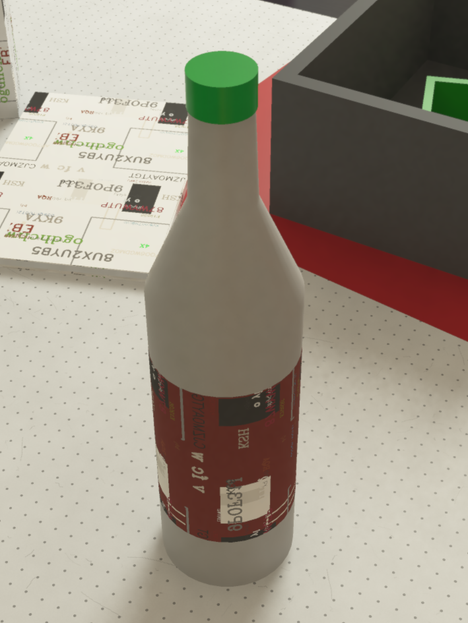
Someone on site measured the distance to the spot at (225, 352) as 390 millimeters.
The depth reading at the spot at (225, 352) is 390 millimeters.
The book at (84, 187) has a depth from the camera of 692 millimeters.
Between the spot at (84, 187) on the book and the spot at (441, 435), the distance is 277 millimeters.
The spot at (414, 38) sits 779 millimeters from the camera.
